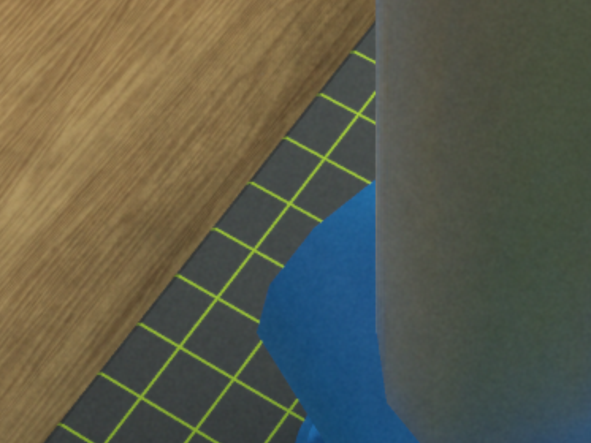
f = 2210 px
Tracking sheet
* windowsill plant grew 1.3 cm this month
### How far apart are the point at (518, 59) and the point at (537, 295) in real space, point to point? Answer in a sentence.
The point at (518, 59) and the point at (537, 295) are 8.7 cm apart.

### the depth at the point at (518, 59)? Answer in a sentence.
The range from the camera to the point at (518, 59) is 40.7 cm.

